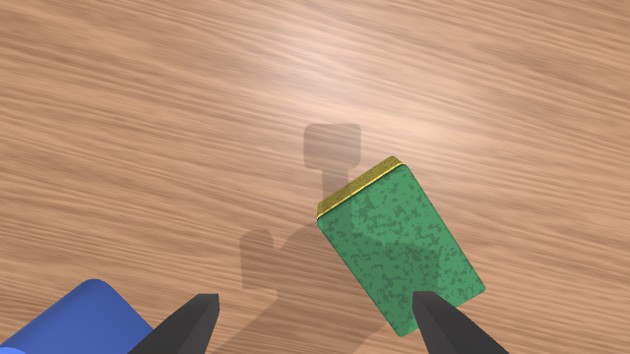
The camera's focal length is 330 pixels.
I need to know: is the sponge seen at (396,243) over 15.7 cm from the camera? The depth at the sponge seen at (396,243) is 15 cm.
No.
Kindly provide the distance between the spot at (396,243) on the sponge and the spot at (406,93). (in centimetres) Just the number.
7.3
